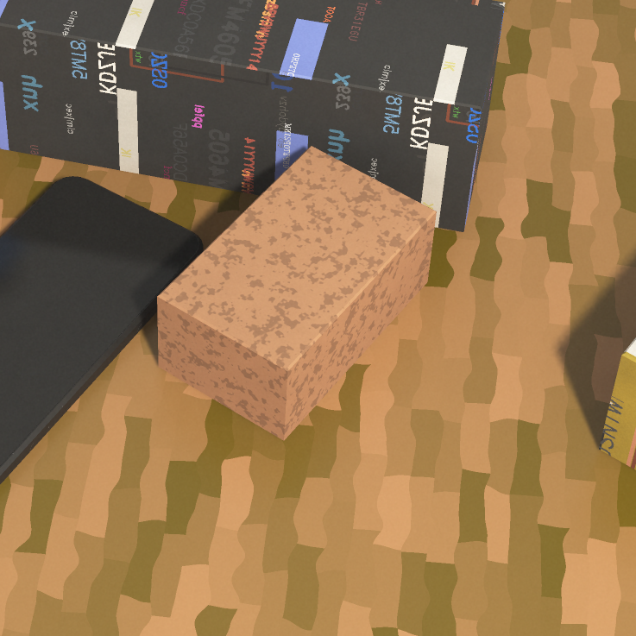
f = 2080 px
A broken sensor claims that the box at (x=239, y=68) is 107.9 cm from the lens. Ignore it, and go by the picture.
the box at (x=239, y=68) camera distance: 83.2 cm
